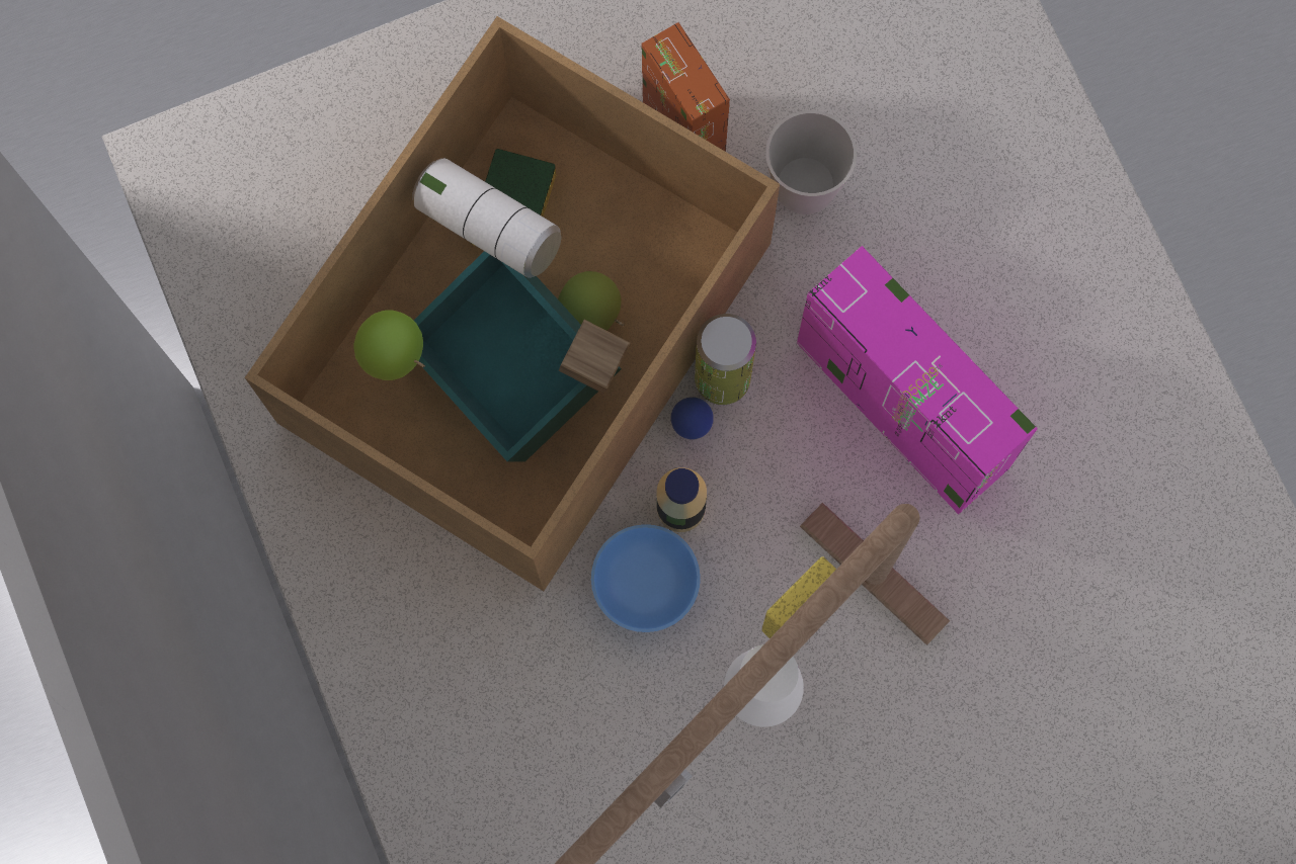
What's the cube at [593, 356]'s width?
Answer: Roughly 0.04 m
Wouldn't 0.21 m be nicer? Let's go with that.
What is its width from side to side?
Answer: Roughly 0.04 m
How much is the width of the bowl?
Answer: Roughly 0.1 m
